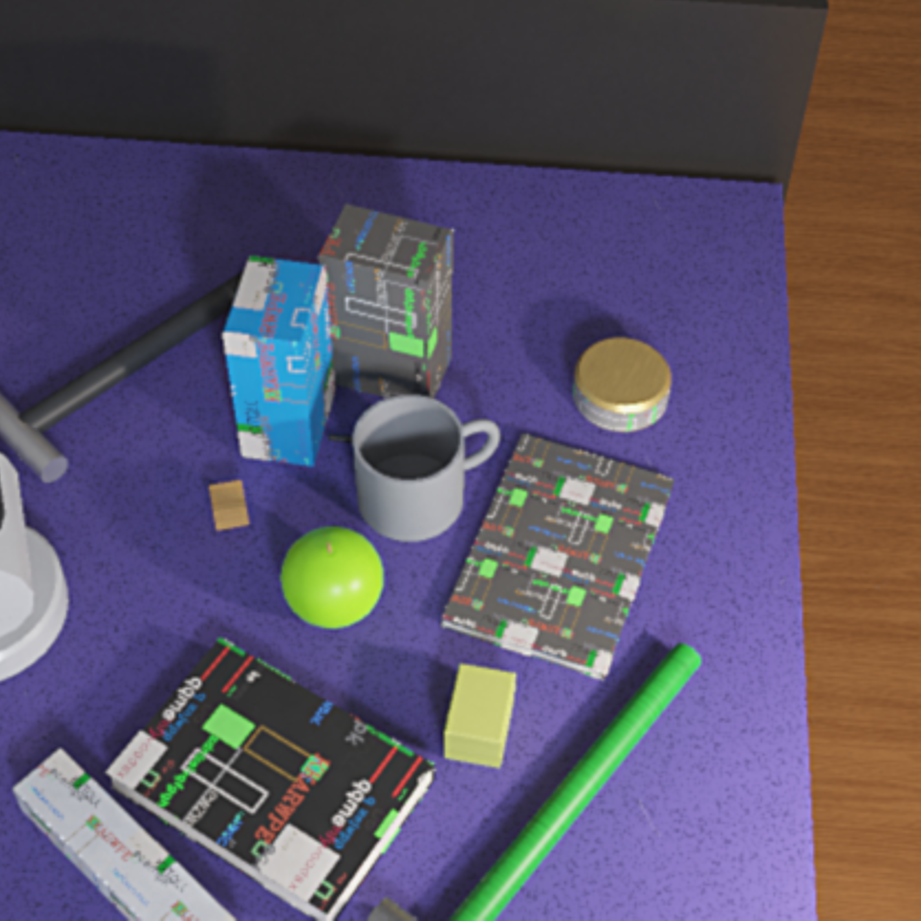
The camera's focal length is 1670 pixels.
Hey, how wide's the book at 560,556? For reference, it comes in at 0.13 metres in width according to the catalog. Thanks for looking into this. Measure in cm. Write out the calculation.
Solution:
True size ~ 13.0 cm (given)
Answer: 13.0 cm
